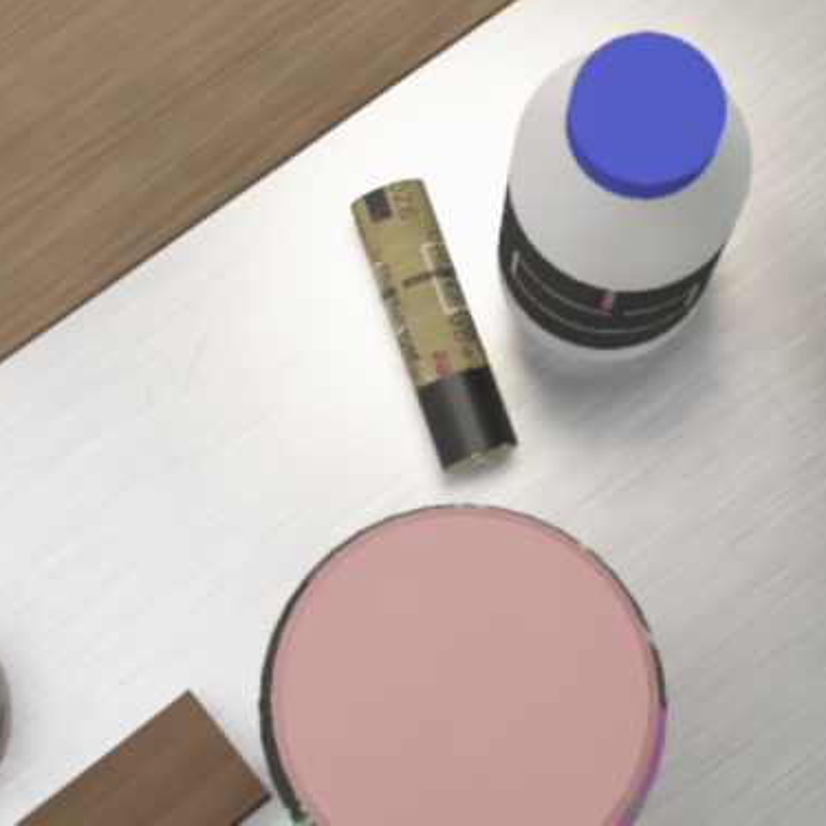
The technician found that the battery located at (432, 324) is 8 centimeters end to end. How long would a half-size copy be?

It works out to 4 centimeters.

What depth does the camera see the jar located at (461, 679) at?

That's 76 centimeters.

